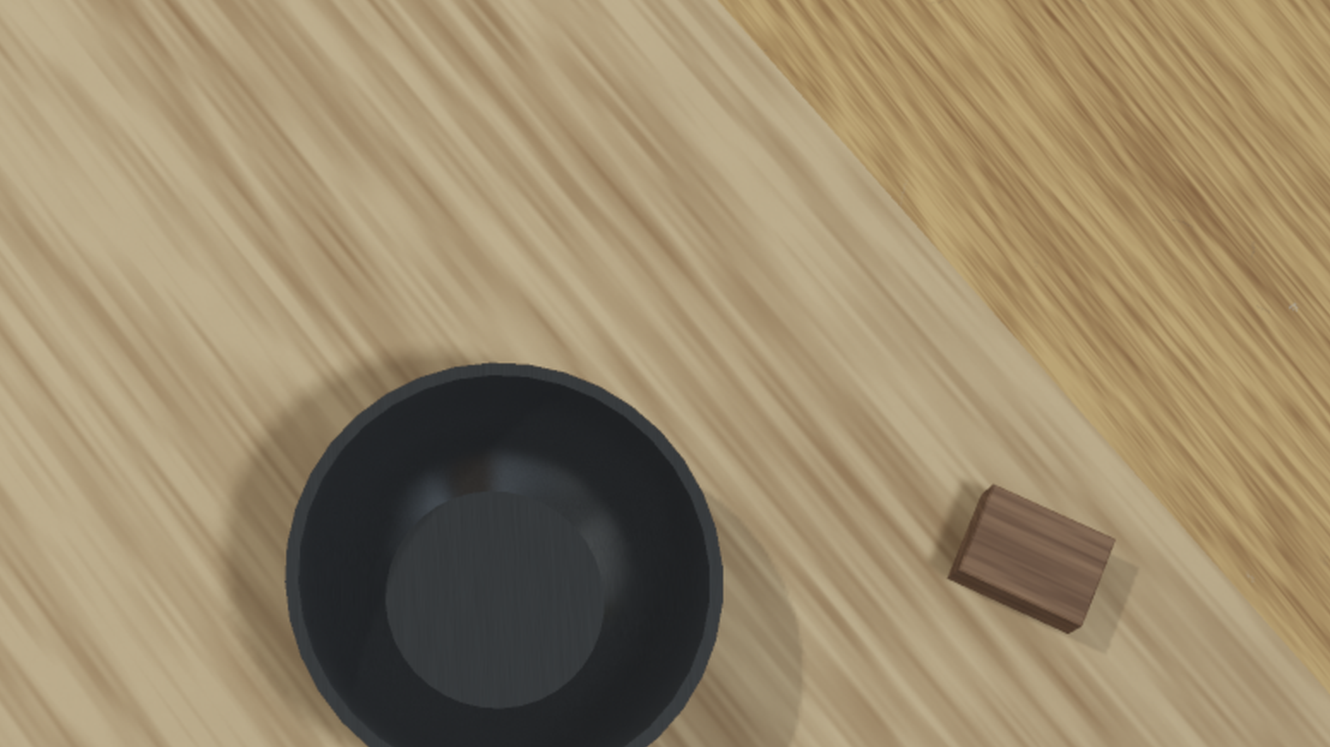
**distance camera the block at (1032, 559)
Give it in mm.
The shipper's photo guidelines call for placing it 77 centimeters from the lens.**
It's about 580 mm away.

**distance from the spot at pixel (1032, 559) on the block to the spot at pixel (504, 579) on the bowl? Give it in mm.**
About 122 mm apart.

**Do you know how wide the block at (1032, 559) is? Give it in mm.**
Maybe 32 mm.

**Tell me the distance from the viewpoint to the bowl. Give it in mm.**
The camera is 588 mm from the bowl.

